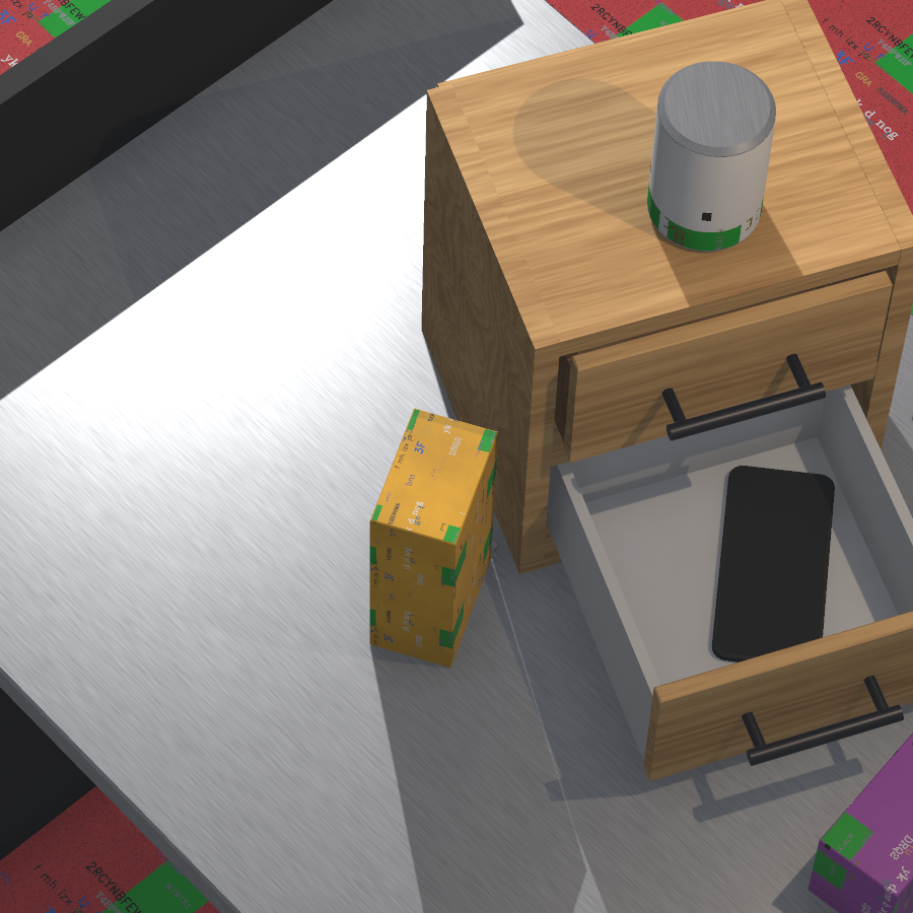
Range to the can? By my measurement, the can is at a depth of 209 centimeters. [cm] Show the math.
Depth = 209.0 cm (from the question)
There's nothing to calculate: the depth is 209.0 cm.
